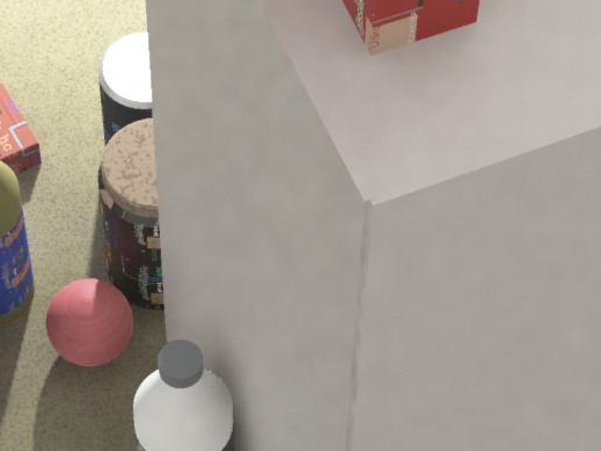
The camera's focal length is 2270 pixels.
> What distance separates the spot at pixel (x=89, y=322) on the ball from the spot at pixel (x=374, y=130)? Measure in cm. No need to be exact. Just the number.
63
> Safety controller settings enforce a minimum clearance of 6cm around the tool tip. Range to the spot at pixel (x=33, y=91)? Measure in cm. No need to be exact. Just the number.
188
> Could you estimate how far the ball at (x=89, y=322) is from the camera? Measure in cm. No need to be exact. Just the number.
169
